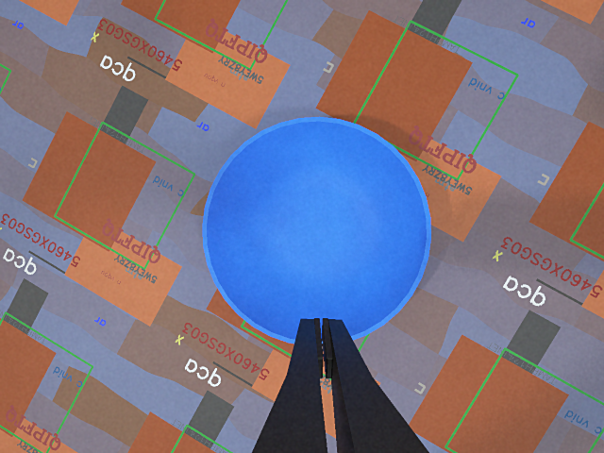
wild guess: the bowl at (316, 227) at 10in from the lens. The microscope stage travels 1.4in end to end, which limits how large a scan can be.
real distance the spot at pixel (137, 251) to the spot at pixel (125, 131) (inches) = 4
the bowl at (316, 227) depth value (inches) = 12
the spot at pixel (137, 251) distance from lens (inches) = 13
